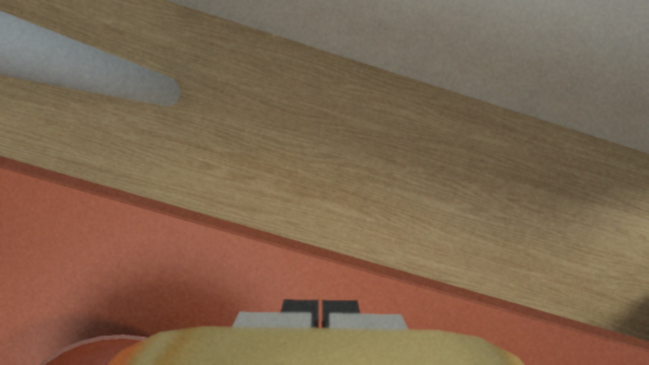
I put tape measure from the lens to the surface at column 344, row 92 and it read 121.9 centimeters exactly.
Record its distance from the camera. 121.9 centimeters
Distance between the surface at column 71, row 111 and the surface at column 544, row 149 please About 149.3 centimeters
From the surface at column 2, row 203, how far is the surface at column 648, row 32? About 74.6 centimeters
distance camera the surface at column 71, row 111 About 120.5 centimeters
